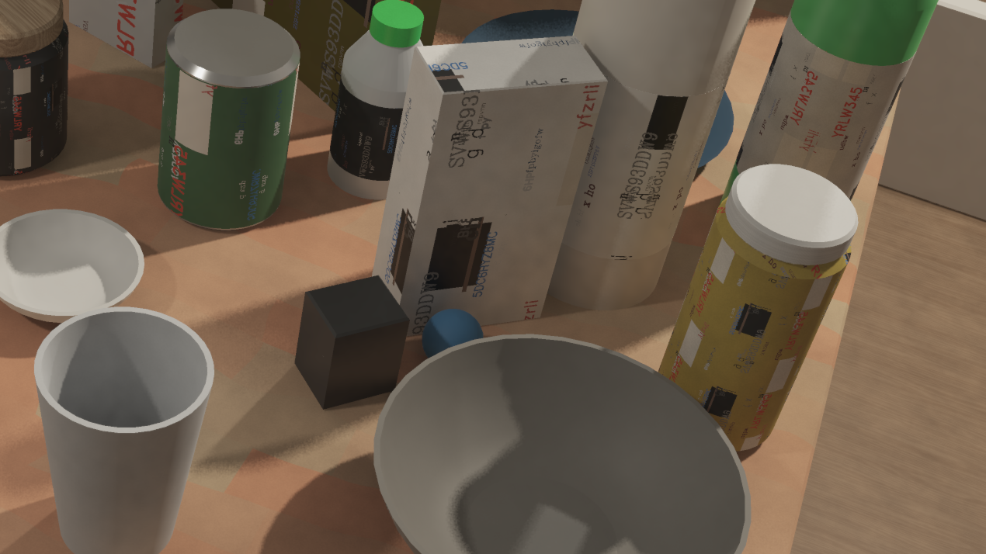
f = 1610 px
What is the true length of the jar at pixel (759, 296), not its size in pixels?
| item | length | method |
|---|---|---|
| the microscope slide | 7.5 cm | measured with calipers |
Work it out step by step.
Depth ≈ 83.1 cm
Edges: (705, 408), (811, 171)
Size in the image = √((811 − 705)² + (408 − 171)²) = 260 px
Actual size = depth × size in the image / focal length = 83.1 × 260 / 1610 = 13.4 cm
